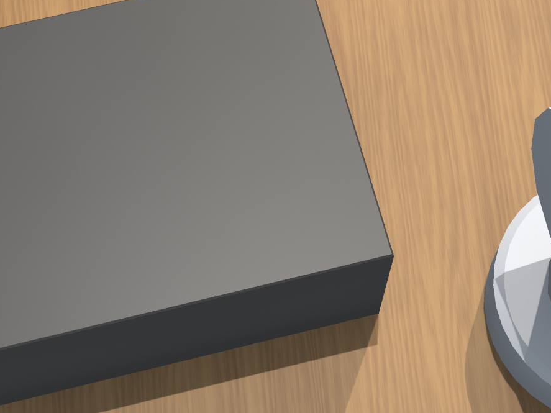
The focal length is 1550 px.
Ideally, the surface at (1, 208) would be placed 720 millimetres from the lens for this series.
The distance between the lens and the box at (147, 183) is 633 millimetres.
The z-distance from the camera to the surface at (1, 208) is 628 millimetres.
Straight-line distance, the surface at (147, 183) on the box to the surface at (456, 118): 173 millimetres.
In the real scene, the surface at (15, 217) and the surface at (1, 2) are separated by 165 millimetres, point to point.
